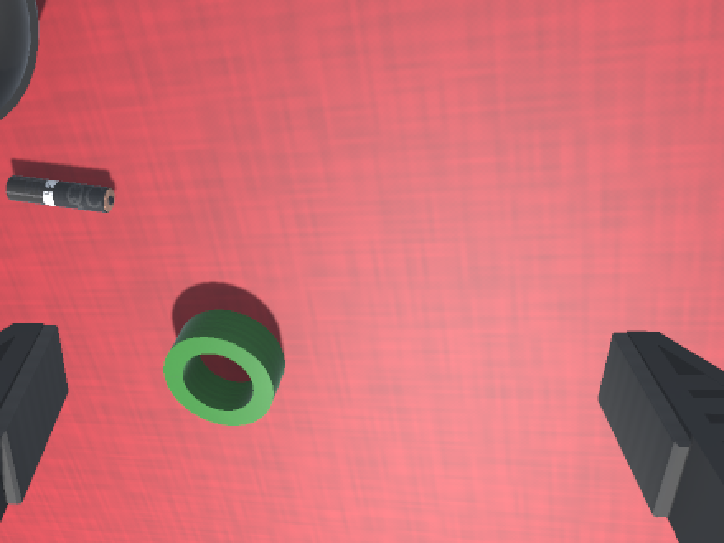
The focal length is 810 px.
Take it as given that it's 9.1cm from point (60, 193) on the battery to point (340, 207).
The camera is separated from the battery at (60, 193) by 25.2cm.
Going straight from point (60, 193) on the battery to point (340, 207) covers 9.1cm.
